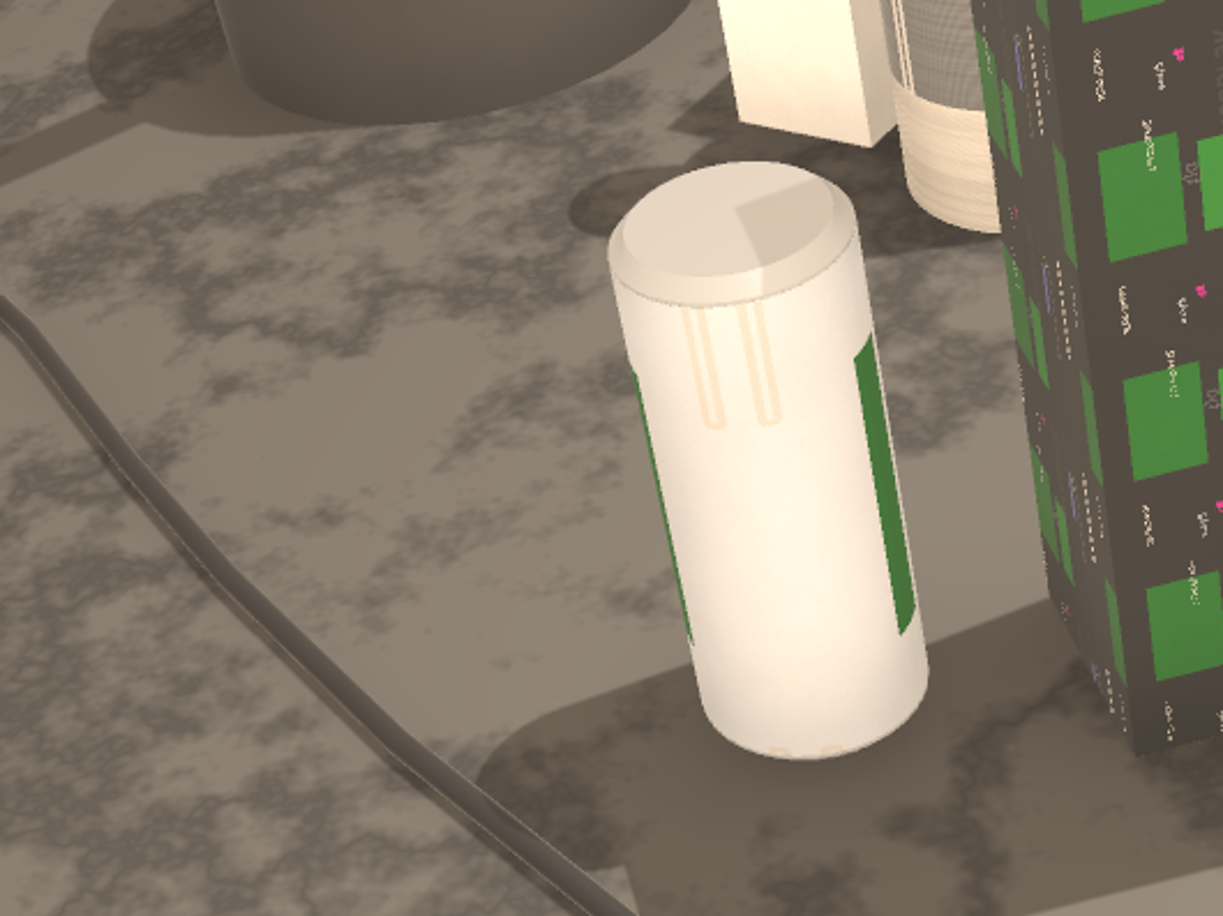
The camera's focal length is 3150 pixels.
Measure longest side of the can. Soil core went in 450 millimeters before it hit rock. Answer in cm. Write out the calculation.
Depth ≈ 70.0 cm
Opposite edges: (720, 164), (819, 758)
Size in pixels = √((819 − 720)² + (758 − 164)²) = 602 px
Actual size = depth × size in pixels / focal length = 70.0 × 602 / 3150 = 13.4 cm
